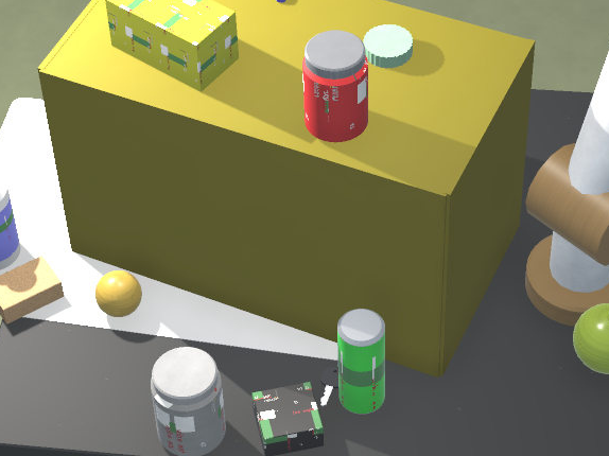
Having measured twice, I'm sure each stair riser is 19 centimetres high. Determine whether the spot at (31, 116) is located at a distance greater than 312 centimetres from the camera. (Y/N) N.
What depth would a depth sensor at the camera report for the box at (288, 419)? Approximately 206 centimetres.
